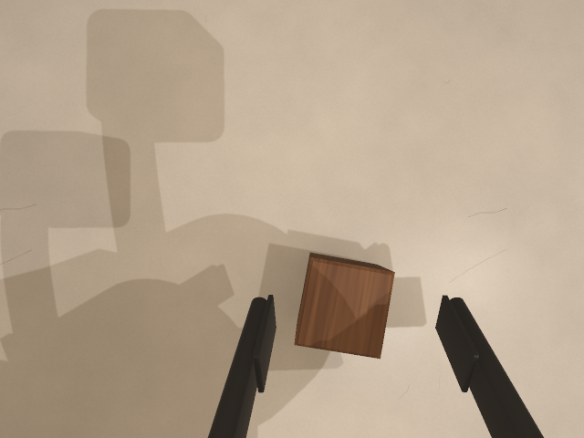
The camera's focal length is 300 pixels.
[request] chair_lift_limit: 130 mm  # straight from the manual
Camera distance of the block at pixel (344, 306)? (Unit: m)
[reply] 0.105
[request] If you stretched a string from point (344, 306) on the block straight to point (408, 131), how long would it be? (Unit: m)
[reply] 0.087
